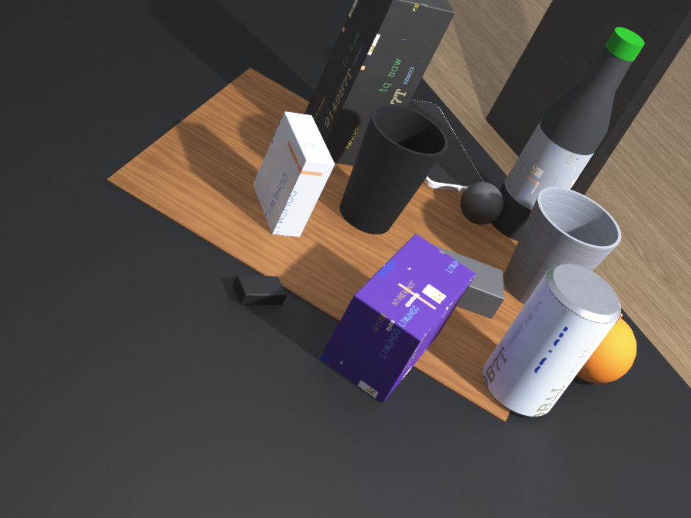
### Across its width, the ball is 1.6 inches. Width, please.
1.6 inches

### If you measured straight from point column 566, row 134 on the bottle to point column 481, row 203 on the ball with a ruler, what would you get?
4.1 inches

